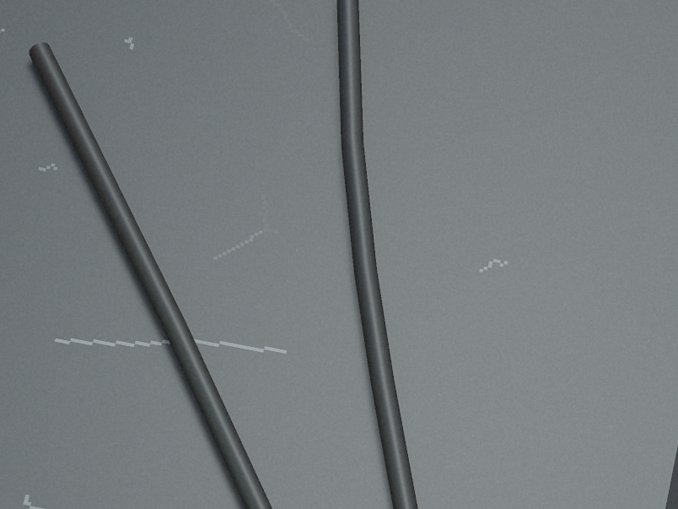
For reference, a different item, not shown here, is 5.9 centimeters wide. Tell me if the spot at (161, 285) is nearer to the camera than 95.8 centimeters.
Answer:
yep
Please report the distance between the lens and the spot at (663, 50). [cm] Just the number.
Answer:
65.5
